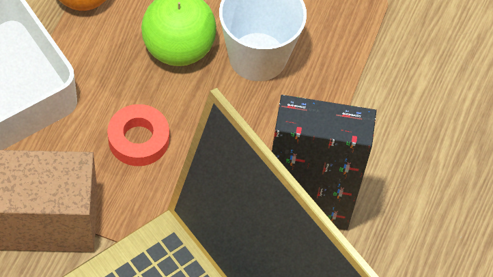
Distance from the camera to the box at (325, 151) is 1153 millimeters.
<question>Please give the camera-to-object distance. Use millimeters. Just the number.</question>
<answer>1153</answer>
